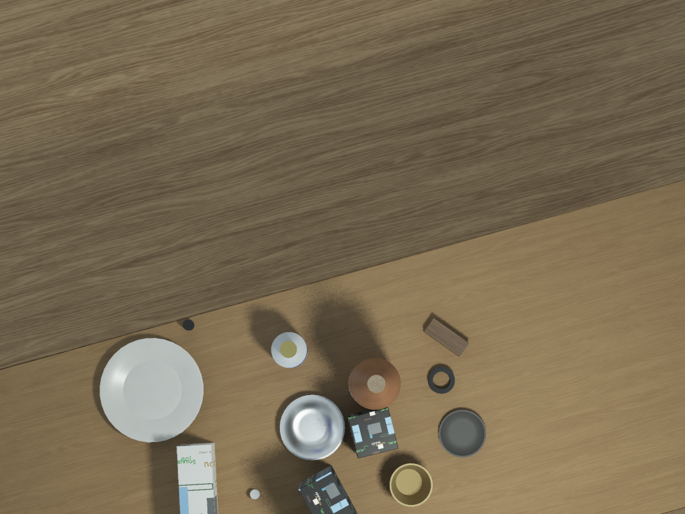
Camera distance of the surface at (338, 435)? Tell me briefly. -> Somewhere near 3.18m.
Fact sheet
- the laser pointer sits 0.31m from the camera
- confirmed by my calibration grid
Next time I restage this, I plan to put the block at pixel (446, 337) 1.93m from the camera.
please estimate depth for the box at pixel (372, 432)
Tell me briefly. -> 2.99m, roughly.
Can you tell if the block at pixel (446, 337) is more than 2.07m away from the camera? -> Yep
